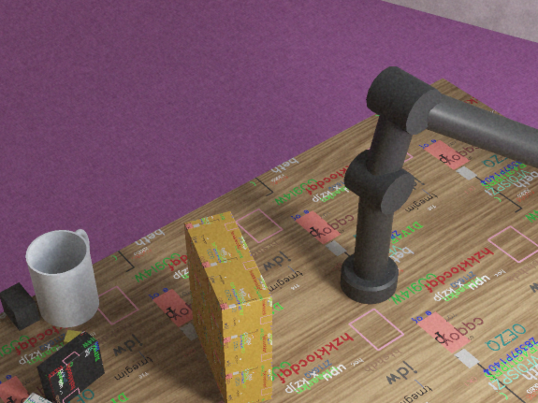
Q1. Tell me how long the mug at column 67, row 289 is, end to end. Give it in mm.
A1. The span of the mug at column 67, row 289 along its longest direction is 138 mm.

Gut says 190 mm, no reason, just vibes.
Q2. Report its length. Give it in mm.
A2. The true length of the mug at column 67, row 289, not its pixel size, is 138 mm.

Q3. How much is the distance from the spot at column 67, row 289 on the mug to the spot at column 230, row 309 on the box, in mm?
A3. The segment joining the spot at column 67, row 289 on the mug and the spot at column 230, row 309 on the box has a length of 300 mm.

